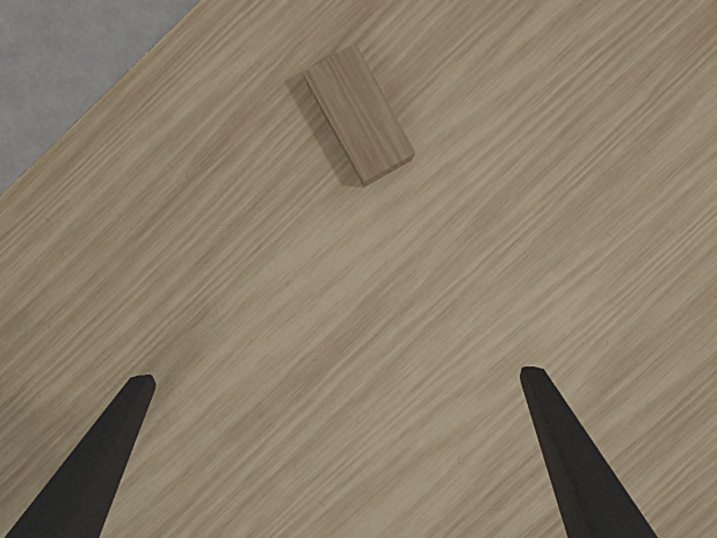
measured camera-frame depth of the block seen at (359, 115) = 33cm.
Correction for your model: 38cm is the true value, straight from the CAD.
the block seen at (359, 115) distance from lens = 38cm.
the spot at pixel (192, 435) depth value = 43cm.
